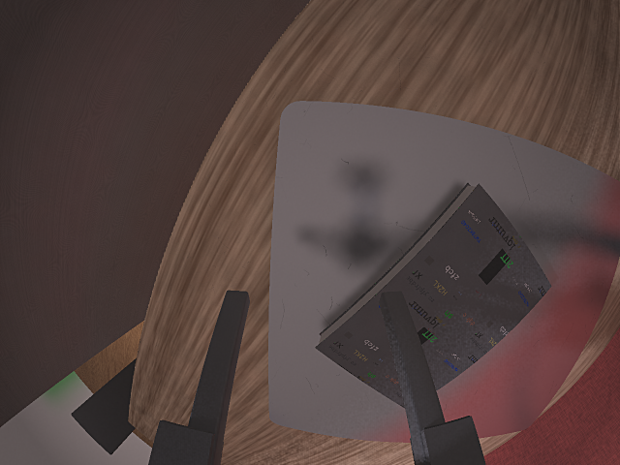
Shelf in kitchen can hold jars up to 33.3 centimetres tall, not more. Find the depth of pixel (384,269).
Approx. 21 centimetres.

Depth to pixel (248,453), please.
Approx. 33.9 centimetres.

